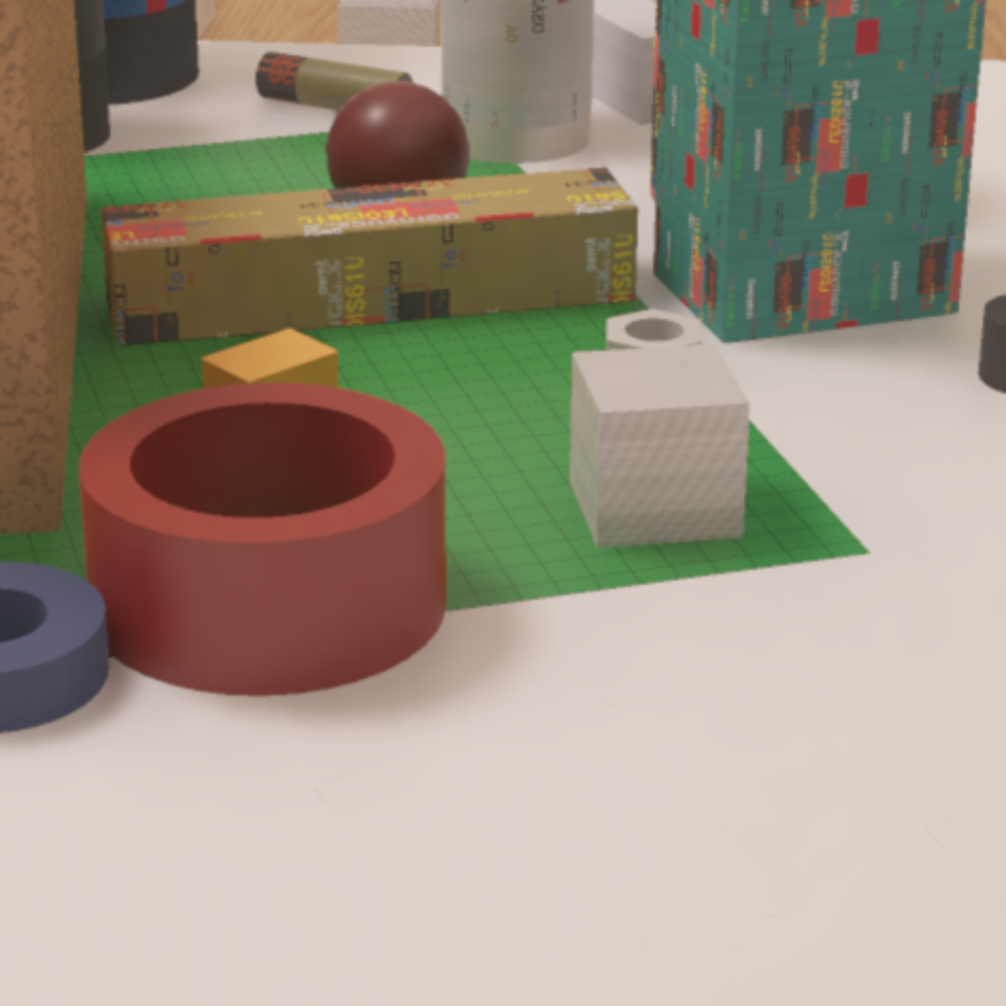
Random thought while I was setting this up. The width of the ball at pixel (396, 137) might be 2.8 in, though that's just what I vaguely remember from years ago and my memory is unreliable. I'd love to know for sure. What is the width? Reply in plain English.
Approximately 2.1 in.
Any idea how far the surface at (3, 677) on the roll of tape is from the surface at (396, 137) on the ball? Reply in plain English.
Roughly 14.8 in in a straight line.
